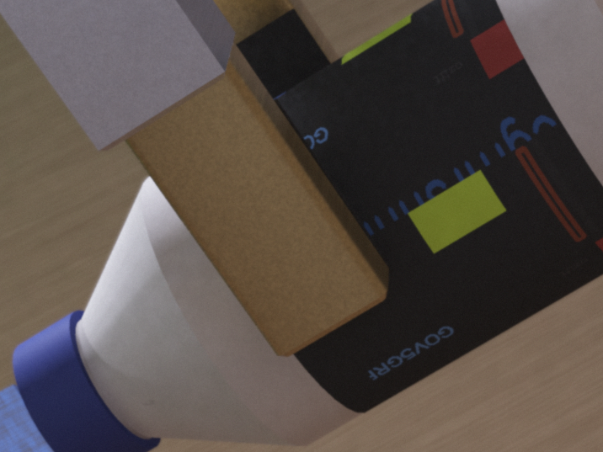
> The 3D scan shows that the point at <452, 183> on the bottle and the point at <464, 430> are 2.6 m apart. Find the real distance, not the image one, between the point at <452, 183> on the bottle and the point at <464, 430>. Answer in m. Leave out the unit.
2.6
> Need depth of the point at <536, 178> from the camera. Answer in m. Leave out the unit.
0.503
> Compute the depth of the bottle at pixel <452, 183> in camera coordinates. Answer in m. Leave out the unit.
0.506
